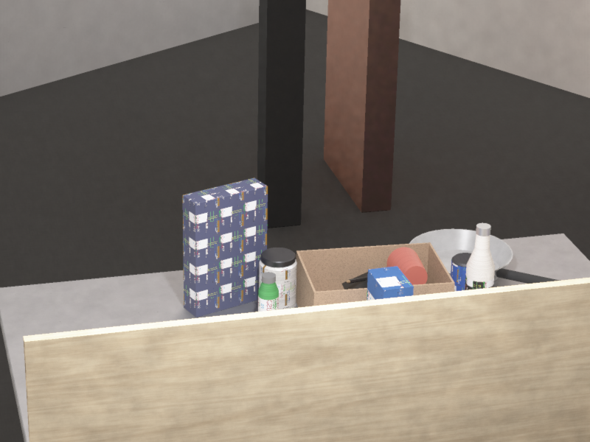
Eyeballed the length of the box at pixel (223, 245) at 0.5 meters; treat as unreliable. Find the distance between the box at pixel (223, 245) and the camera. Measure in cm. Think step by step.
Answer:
Physical span ~ 27.7 cm
Edge pixels: (225, 185), (225, 309)
Span in pixels = 309 - 185 = 124 px
Focal length ~ 1640 px
Distance from the camera = focal length * physical span / span in pixels = 1640 * 27.7 / 124 = 366.4 cm
